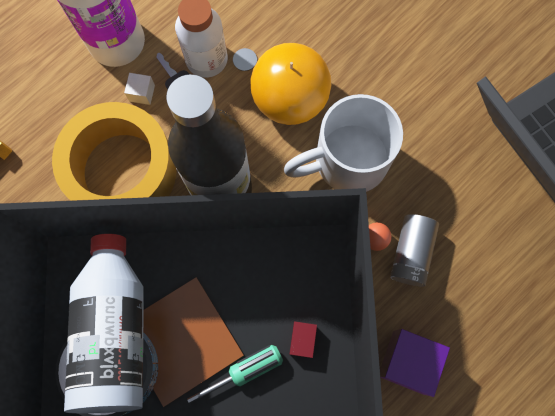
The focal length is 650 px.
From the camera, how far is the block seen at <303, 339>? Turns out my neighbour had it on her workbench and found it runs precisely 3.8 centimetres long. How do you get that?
True span ≈ 3.8 cm (given)
Endpoints: (300, 356), (305, 323)
Span in the image = √((305 - 300)² + (356 - 323)²) = 33 px
Depth = focal length · true span / span in the image = 650 · 3.8 / 33 = 74.8 cm
